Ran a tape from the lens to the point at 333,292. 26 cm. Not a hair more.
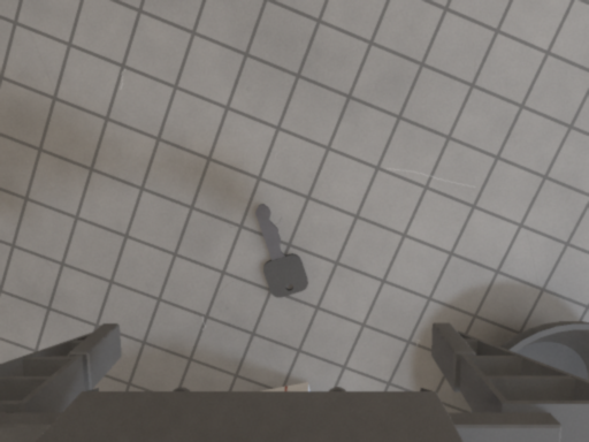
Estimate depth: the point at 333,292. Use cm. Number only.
26
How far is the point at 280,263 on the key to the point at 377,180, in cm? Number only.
6.6
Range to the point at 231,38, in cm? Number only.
23.3
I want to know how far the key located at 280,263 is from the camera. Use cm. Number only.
25.4
